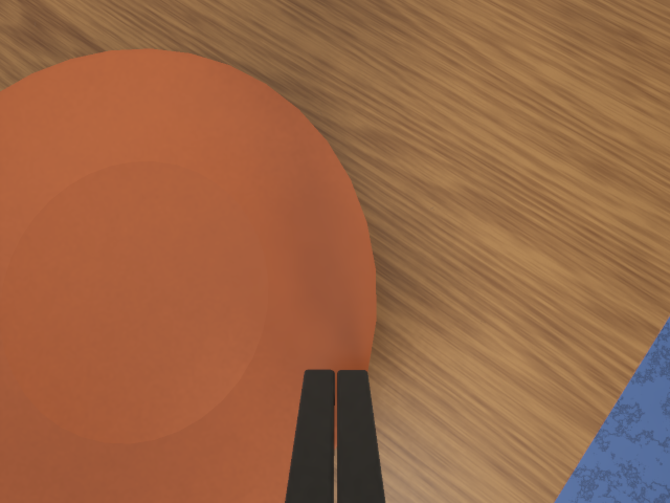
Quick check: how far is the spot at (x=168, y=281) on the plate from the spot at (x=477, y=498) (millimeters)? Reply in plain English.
About 175 millimeters.
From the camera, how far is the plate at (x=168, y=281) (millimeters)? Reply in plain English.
About 176 millimeters from the camera.
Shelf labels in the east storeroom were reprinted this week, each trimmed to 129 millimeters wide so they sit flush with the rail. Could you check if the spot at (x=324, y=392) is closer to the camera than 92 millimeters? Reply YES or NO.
NO.
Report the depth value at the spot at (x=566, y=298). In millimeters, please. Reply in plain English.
That's 165 millimeters.
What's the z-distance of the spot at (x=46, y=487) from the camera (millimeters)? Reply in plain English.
The camera is 159 millimeters from the spot at (x=46, y=487).
